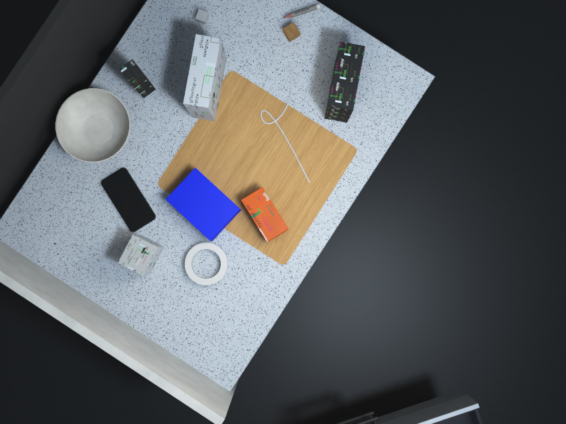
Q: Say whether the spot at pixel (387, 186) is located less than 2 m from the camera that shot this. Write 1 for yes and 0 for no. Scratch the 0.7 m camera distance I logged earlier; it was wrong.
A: 0
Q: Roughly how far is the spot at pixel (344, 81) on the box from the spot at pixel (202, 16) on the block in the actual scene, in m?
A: 0.4 m
